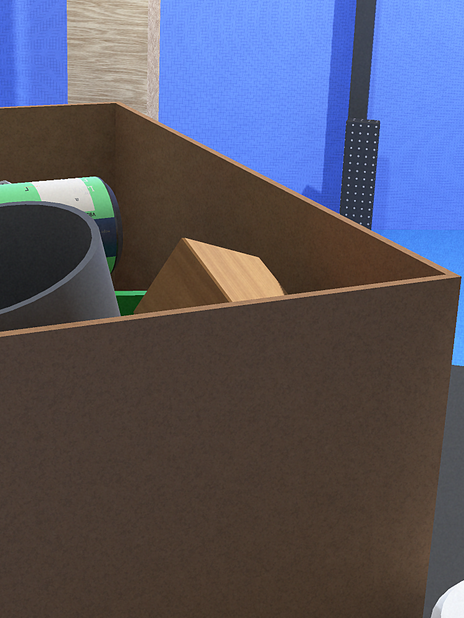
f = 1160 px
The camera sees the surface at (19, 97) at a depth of 325.5cm.
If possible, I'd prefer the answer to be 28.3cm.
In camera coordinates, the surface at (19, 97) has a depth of 325.5cm.
